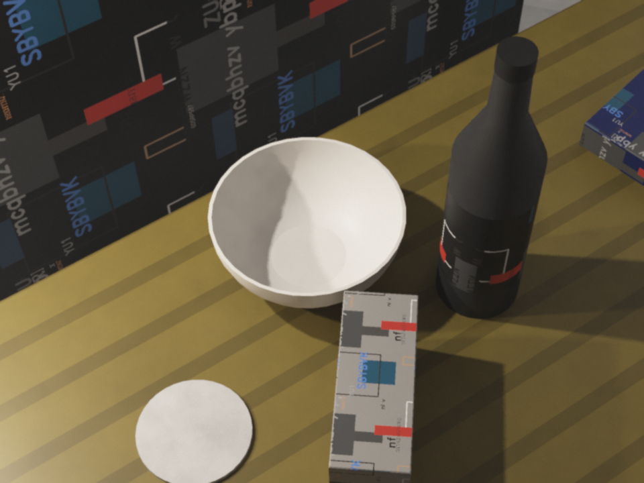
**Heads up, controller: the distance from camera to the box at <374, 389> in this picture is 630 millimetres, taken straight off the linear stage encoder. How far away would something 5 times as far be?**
3150 millimetres.

